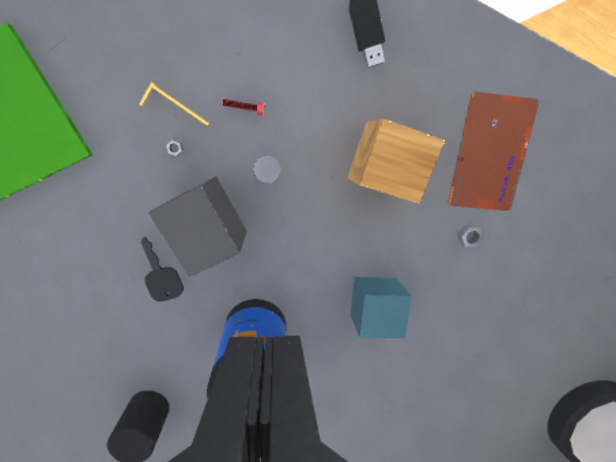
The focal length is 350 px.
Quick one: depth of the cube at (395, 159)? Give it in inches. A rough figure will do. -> About 9 inches
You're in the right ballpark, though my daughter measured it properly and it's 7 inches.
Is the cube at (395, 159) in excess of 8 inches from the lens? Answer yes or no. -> No
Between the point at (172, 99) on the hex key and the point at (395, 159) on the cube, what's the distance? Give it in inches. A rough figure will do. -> About 5 inches
